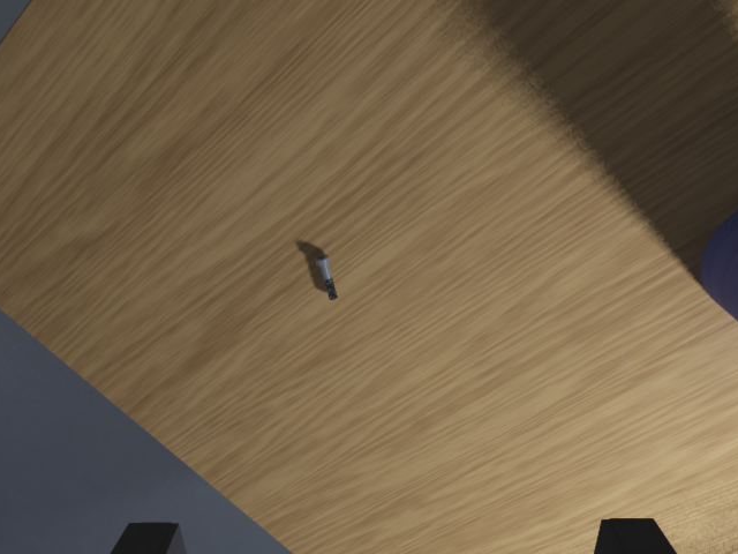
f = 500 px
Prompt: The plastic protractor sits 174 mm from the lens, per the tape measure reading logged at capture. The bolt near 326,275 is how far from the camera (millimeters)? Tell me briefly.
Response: It's roughly 326 mm from the lens.

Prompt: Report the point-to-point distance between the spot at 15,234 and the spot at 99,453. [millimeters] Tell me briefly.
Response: My estimate is 1388 mm.

